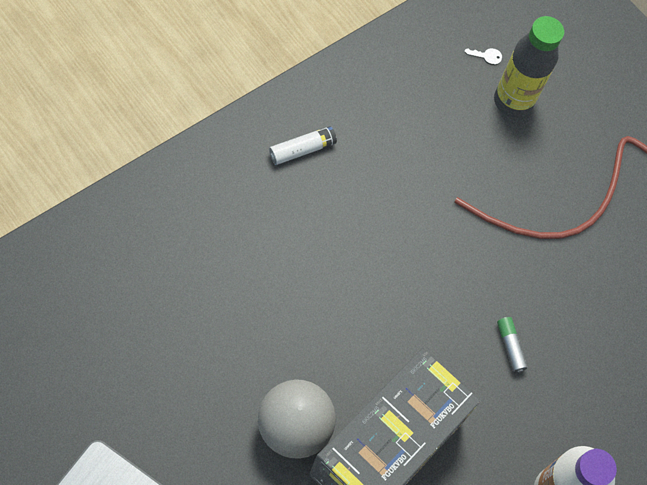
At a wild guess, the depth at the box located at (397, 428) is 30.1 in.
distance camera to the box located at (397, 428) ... 36.4 in
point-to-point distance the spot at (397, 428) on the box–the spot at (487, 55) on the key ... 17.3 in
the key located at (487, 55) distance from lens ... 46.1 in
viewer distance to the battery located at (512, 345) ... 40.6 in
